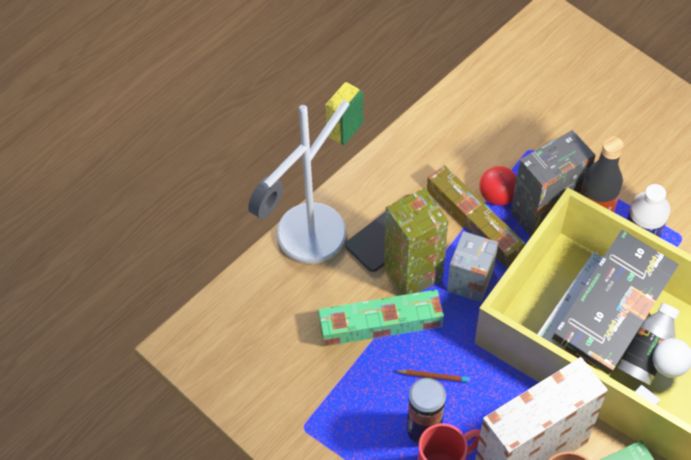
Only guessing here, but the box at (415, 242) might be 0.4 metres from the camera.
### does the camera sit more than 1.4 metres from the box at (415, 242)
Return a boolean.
true

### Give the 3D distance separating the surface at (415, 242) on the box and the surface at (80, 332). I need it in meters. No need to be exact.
around 1.1 metres

